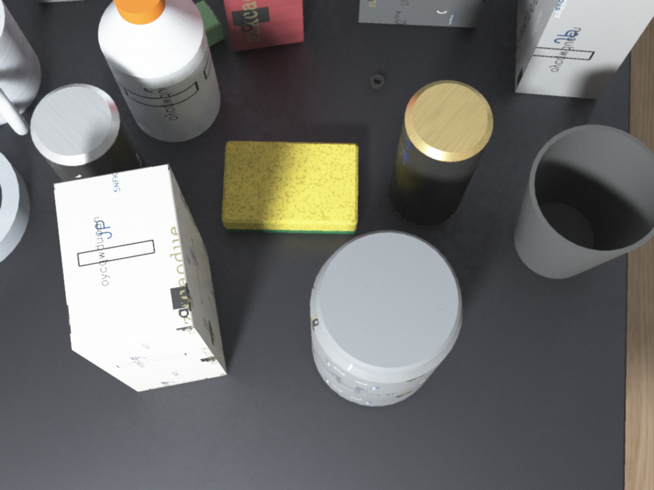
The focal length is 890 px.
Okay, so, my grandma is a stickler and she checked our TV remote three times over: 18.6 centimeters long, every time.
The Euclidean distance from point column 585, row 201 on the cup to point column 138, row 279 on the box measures 33.5 centimeters.
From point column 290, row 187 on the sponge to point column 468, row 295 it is 14.9 centimeters.
